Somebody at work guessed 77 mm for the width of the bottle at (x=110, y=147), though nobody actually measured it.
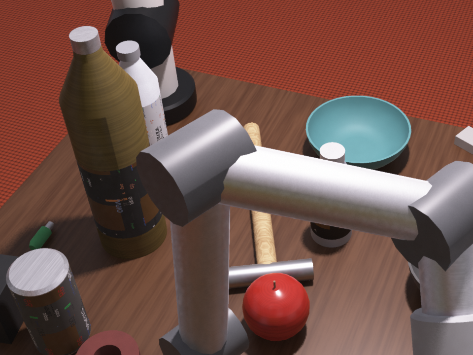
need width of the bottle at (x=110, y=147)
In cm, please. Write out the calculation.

Distance from the camera ≈ 86.9 cm
Edges: (74, 153), (146, 131)
Apparent size = √((146 - 74)² + (153 - 131)²) = 75 px
Focal length ≈ 760 px
Real size = distance from the camera × apparent size / focal length = 86.9 × 75 / 760 = 8.6 cm
